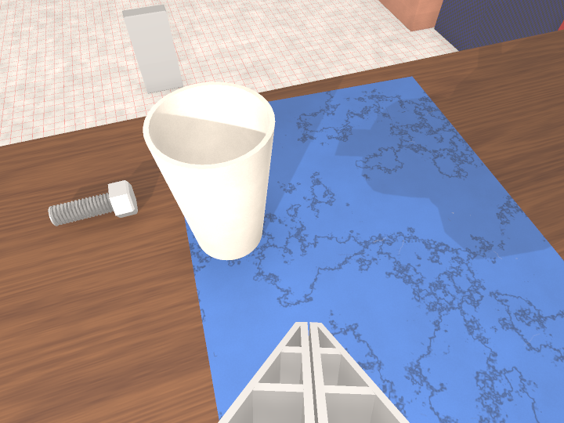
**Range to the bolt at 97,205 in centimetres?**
29.2 centimetres.

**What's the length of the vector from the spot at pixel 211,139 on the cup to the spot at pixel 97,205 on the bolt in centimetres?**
10.7 centimetres.

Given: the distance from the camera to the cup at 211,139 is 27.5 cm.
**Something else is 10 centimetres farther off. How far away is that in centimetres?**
37.5 centimetres.

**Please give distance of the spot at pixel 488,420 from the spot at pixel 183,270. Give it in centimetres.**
22.4 centimetres.

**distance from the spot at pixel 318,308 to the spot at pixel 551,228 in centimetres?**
20.8 centimetres.

